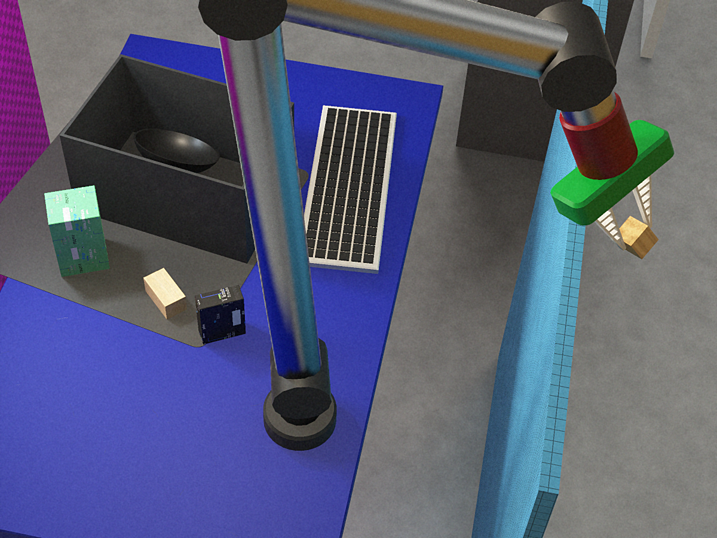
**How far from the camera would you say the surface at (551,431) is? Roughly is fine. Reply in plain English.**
Seen from the camera, the surface at (551,431) lies at a depth of 120 centimeters.

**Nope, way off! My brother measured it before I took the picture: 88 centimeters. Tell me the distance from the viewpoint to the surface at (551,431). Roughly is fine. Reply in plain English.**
The surface at (551,431) is at a depth of 88 centimeters.

